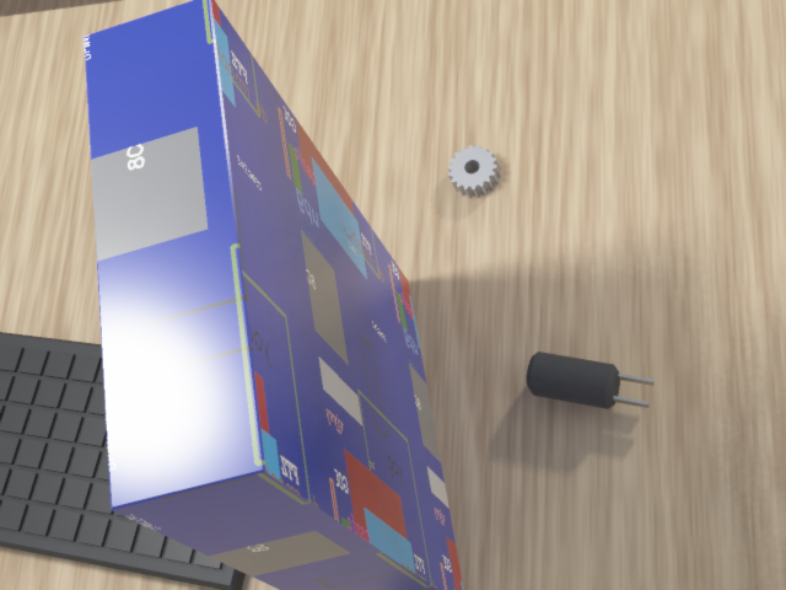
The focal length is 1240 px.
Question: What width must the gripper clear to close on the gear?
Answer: 30 millimeters

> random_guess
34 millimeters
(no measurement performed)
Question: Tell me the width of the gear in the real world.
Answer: 30 millimeters

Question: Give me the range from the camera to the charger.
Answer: 657 millimeters

